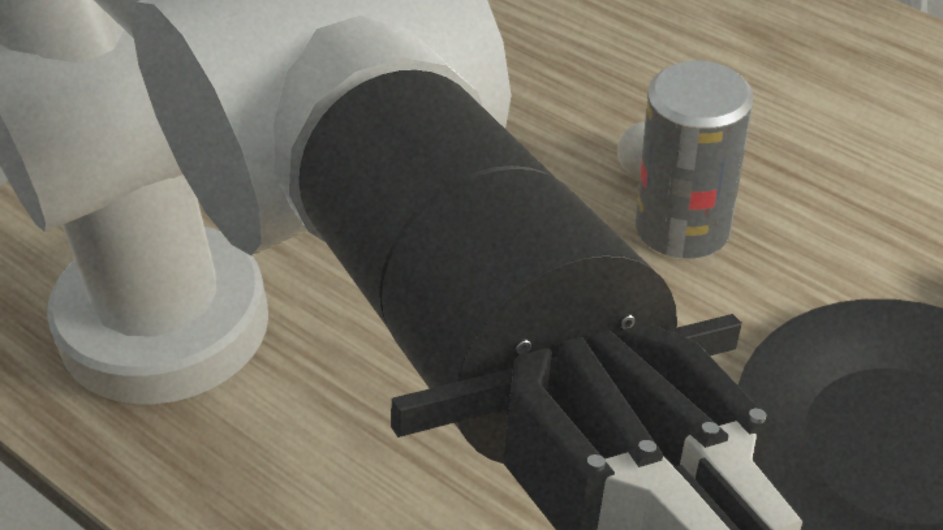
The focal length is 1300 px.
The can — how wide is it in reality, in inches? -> 2.5 inches
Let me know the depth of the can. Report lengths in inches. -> 32.2 inches
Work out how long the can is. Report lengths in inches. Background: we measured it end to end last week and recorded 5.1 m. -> I think there's been a mix-up: it looks like 5.1 inches, not 5.1 m.
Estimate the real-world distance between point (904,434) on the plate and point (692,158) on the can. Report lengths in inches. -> 8.4 inches
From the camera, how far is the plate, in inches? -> 31 inches
